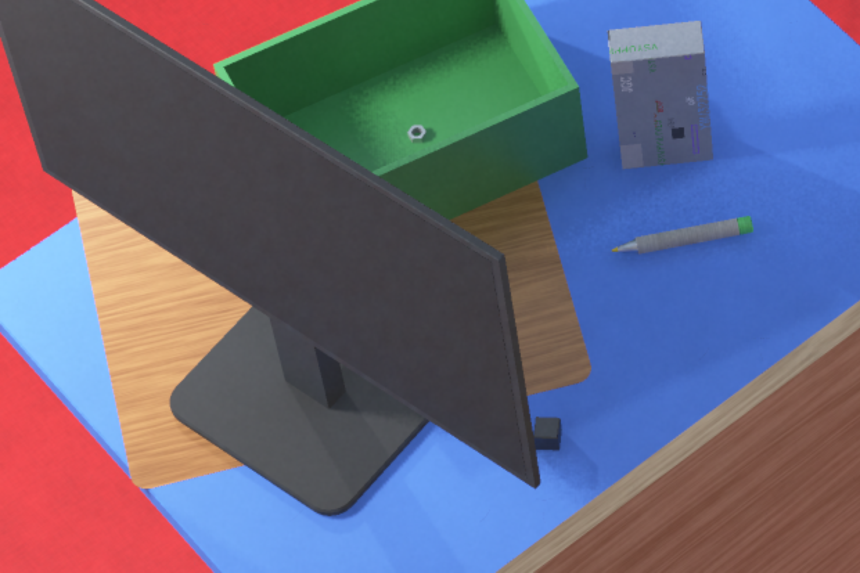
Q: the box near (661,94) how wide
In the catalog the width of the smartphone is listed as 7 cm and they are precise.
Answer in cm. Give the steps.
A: Depth ≈ 385.5 cm
Endpoints: (615, 99), (706, 90)
Apparent size = √((706 - 615)² + (99 - 90)²) = 91 px
Focal length ≈ 4010 px
Real size = depth × apparent size / focal length = 385.5 × 91 / 4010 = 8.7 cm
